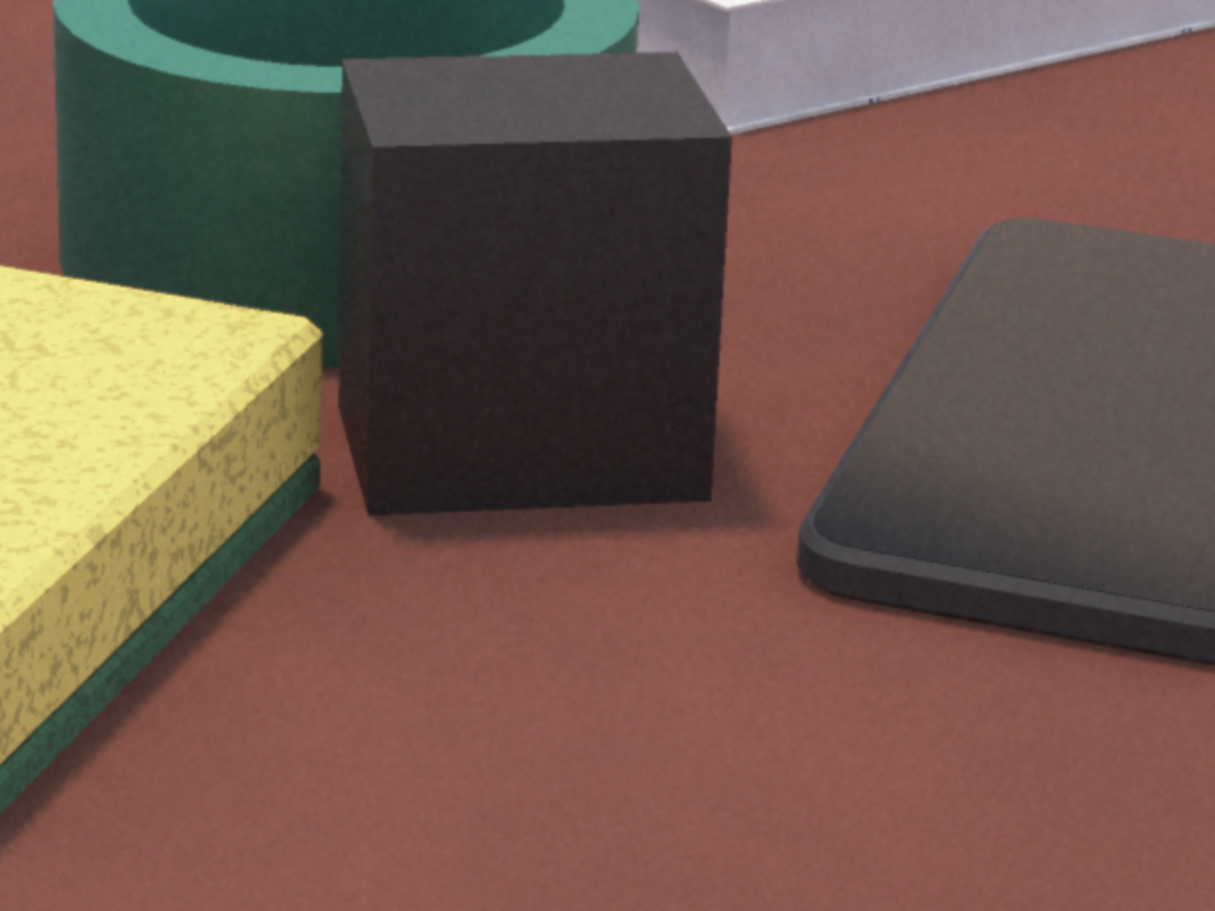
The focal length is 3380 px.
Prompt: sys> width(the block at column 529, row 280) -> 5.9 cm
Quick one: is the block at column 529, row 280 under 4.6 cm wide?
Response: Nope.

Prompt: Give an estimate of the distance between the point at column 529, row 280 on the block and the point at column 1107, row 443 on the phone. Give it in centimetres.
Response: 9.5

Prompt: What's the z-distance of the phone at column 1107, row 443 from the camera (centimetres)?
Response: 51.7

